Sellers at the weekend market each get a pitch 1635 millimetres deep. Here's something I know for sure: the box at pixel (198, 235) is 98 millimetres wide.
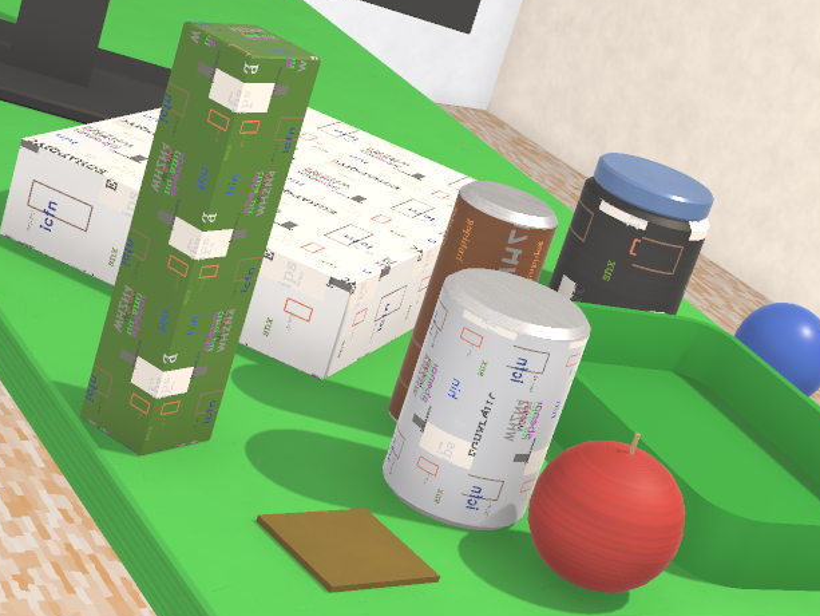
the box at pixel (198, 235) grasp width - 98 millimetres
